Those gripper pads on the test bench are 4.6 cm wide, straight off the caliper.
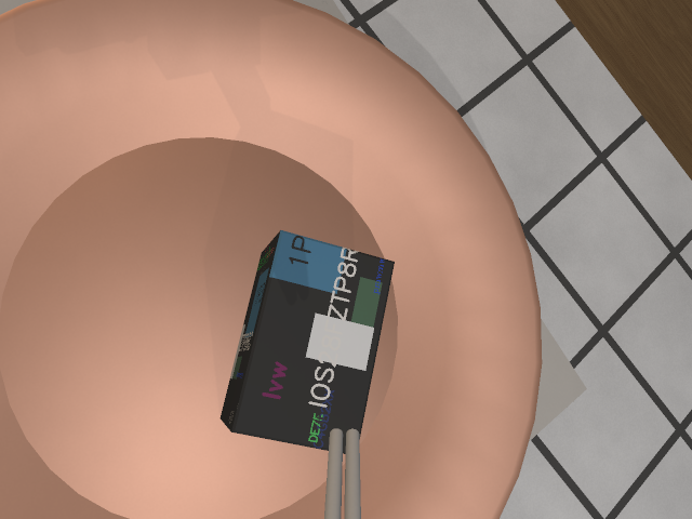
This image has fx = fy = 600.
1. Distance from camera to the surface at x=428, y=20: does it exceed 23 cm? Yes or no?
yes
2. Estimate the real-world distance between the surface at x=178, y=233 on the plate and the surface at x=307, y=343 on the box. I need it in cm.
7.3 cm
